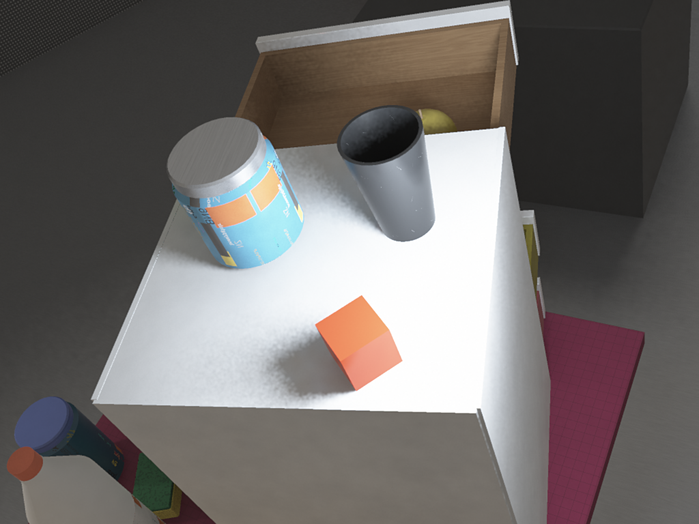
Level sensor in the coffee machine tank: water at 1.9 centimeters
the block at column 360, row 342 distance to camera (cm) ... 54.8
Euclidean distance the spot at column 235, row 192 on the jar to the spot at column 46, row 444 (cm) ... 56.4
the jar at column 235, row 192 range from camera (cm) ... 61.8
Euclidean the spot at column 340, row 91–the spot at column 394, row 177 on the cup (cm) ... 39.9
